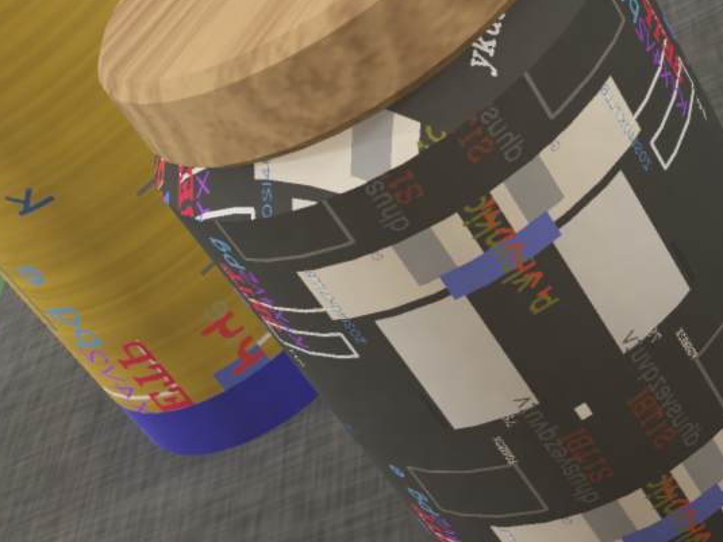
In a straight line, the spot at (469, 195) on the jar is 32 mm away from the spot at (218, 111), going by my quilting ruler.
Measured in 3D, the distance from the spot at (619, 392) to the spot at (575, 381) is 7 mm.
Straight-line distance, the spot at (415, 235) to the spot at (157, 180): 45 mm.
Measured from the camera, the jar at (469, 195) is 173 mm away.
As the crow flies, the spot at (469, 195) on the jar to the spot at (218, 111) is 32 mm.
